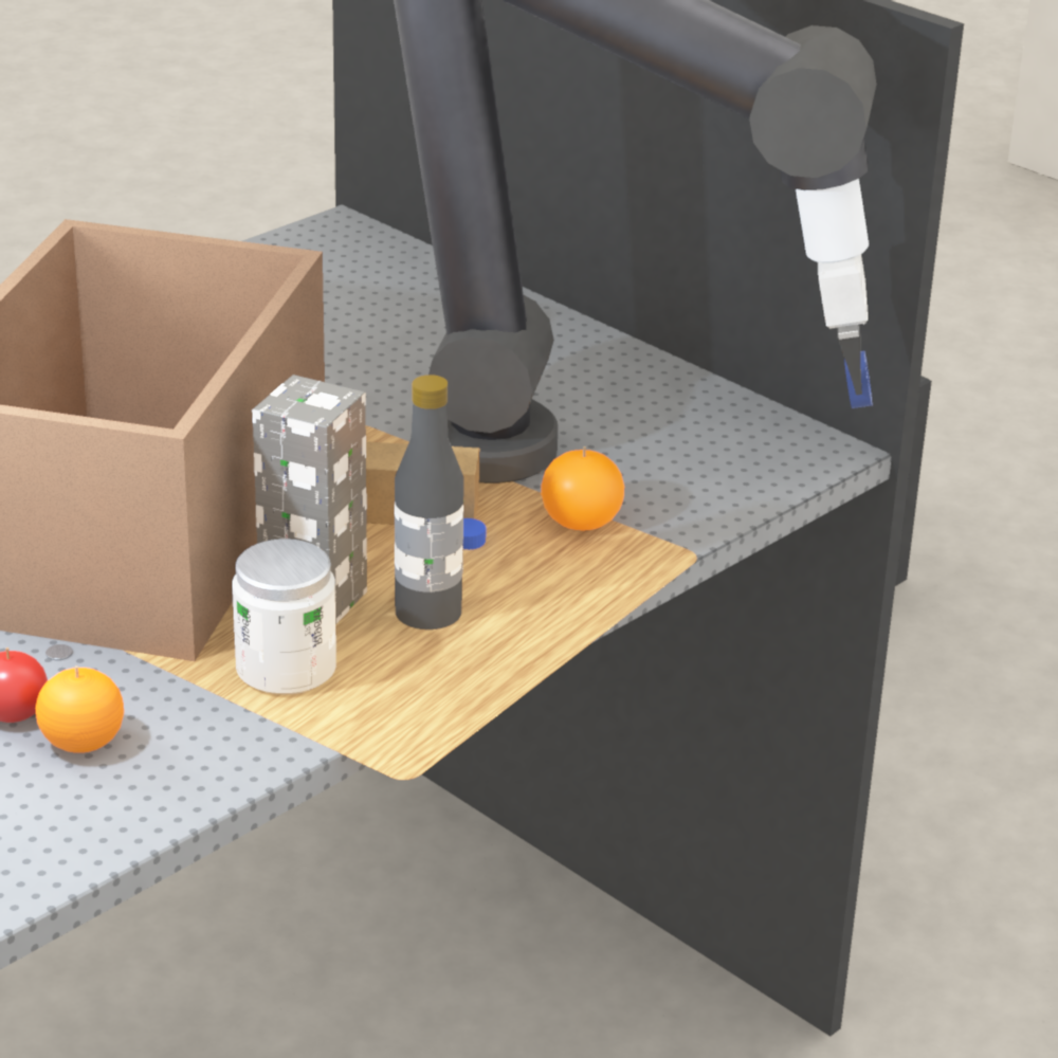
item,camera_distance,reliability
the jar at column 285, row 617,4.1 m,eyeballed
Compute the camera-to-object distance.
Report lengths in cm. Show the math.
Physical span ≈ 13.1 cm
Edge pixels: (283, 539), (285, 694)
Apparent span = √((285 - 283)² + (694 - 539)²) = 155 px
Focal length ≈ 2470 px
Distance = focal length · physical span / apparent span = 2470 · 13.1 / 155 = 208.8 cm
